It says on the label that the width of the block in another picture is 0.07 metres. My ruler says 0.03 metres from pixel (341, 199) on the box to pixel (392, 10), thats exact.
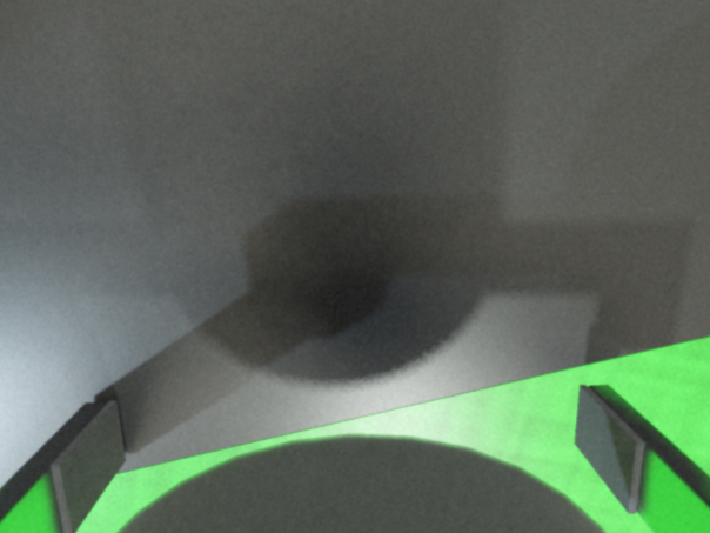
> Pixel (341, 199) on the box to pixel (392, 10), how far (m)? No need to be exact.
0.03 metres
